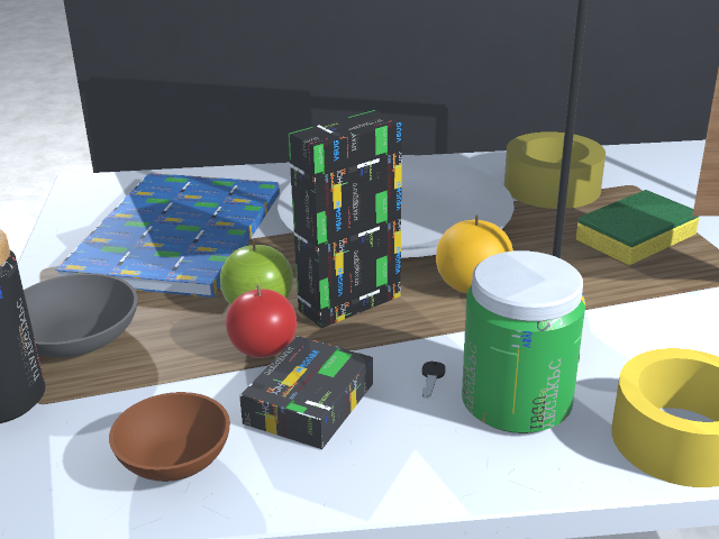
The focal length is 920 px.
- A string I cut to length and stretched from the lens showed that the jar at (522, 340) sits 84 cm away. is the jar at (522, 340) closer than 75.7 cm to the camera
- no
